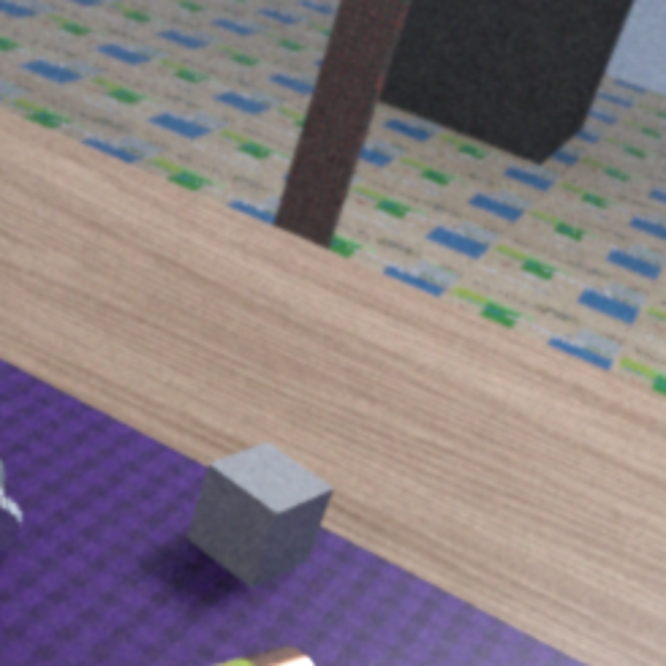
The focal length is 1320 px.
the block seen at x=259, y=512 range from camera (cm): 35.4
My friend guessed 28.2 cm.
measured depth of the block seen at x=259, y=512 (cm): 35.4
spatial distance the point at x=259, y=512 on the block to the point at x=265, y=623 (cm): 3
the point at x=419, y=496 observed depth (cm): 43.5
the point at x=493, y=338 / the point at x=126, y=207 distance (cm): 17.1
